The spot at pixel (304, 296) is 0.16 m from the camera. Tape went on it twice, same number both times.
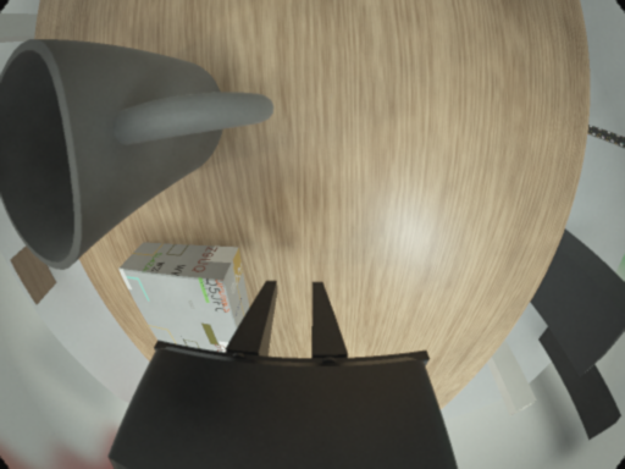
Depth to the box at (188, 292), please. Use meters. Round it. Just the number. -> 0.12
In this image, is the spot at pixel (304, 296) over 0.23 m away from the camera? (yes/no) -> no
